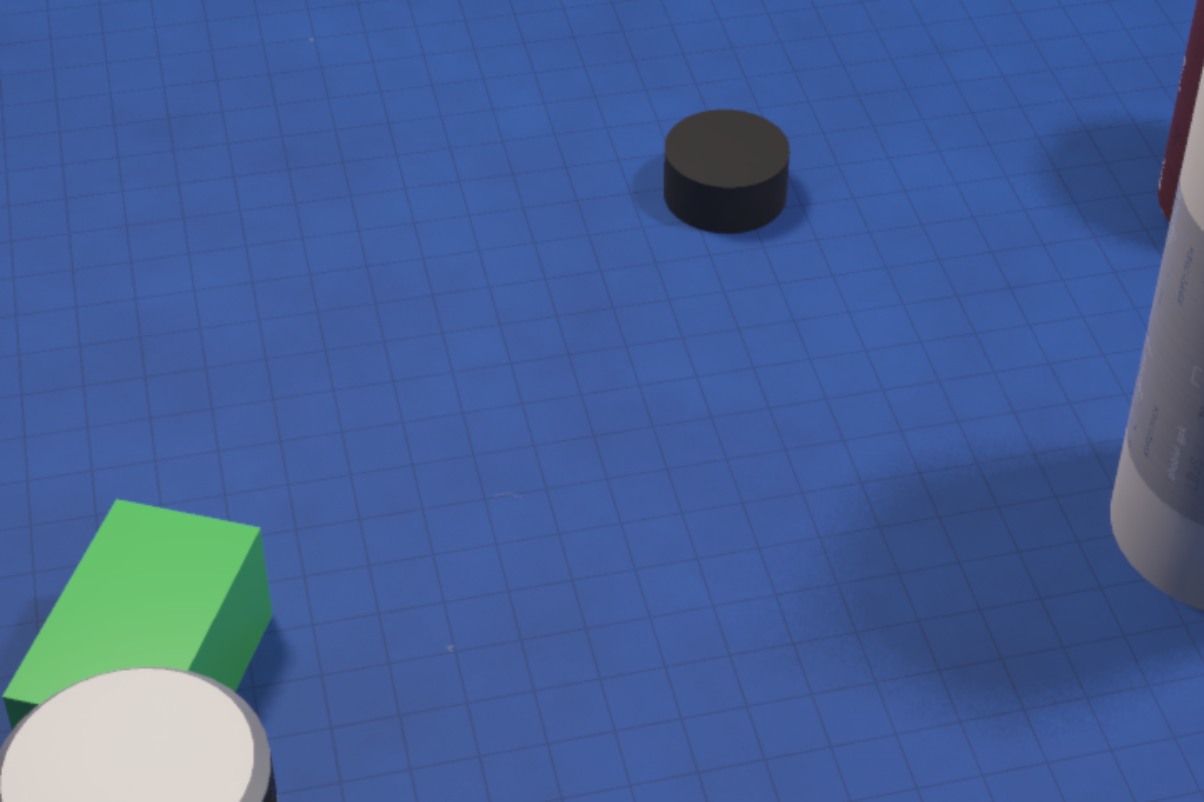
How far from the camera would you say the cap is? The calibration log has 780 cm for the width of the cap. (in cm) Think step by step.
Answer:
780 cm can't be right, so I'll go by the picture.
Physical span ≈ 5.0 cm
Edge pixels: (664, 170), (787, 170)
Apparent span = 787 − 664 = 123 px
Focal length ≈ 2380 px
Depth = focal length × physical span / apparent span = 2380 × 5.0 / 123 = 96.7 cm
